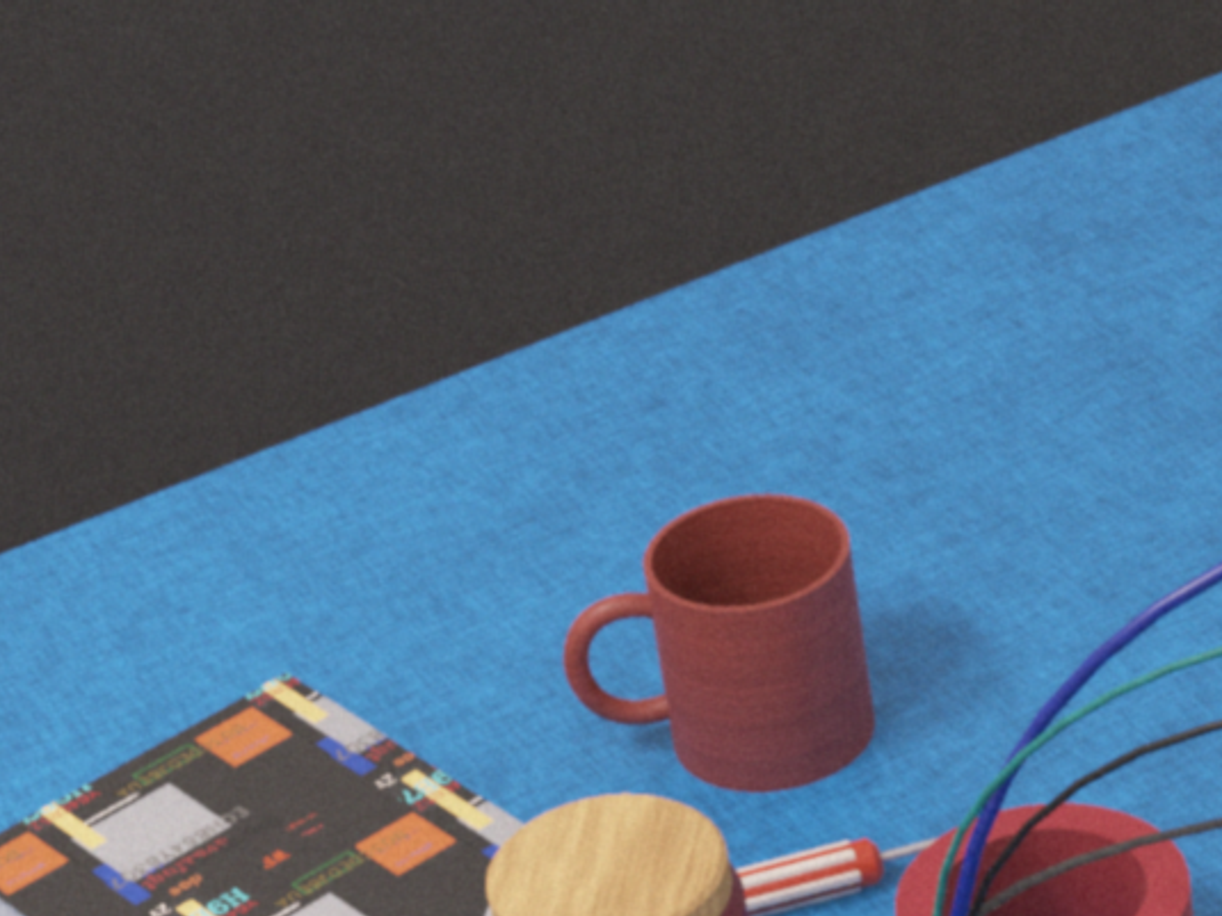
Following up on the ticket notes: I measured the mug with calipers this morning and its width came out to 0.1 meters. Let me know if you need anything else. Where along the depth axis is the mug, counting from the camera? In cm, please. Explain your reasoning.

Actual span ~ 10.0 cm, as given
Endpoints: (565, 671), (861, 628)
Span in pixels = sqrt((861 - 565)**2 + (671 - 628)**2) = 299 px
Focal length ~ 5310 px
Distance = focal length * actual span / span in pixels = 5310 * 10.0 / 299 = 177.6 cm
